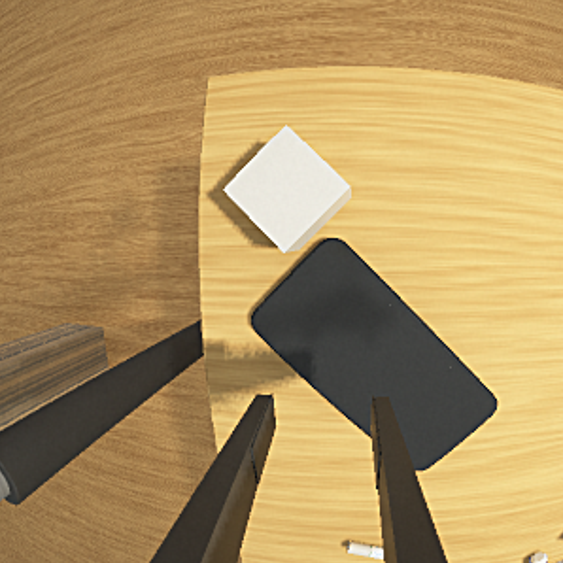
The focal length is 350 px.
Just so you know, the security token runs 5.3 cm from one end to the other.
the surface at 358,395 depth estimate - 20 cm
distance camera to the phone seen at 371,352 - 19 cm
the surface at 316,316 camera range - 20 cm
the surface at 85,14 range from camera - 121 cm
